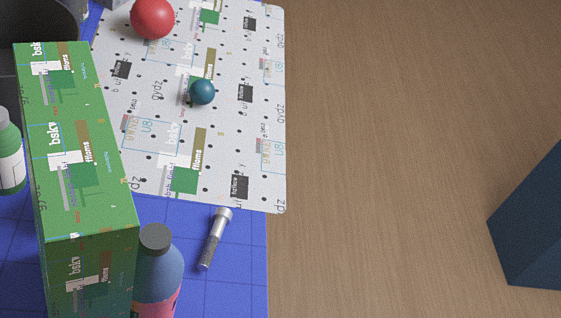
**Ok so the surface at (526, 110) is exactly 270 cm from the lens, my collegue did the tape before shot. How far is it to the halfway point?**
135 cm

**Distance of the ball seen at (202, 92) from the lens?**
86.4 cm

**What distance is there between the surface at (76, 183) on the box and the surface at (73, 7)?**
64.8 cm

